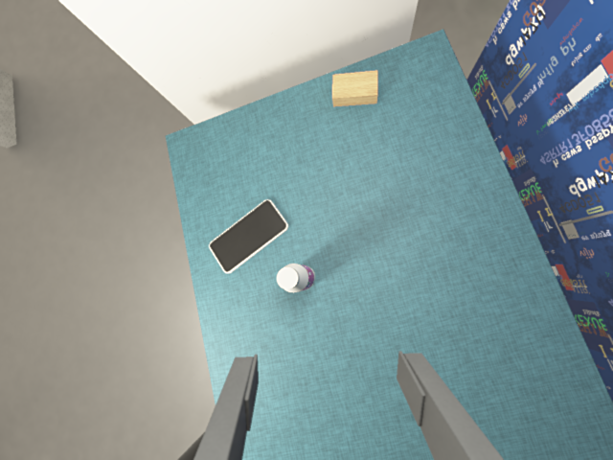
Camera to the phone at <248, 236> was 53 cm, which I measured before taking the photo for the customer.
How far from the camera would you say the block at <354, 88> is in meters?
0.515 m
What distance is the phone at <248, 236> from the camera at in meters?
0.53 m
